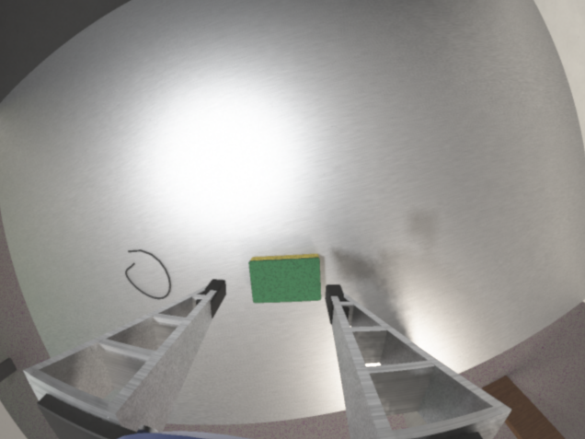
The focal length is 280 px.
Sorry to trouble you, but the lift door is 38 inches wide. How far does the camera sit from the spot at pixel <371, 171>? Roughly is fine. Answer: 16 inches.
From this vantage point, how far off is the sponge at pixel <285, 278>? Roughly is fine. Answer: 16 inches.
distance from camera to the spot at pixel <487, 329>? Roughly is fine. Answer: 17 inches.
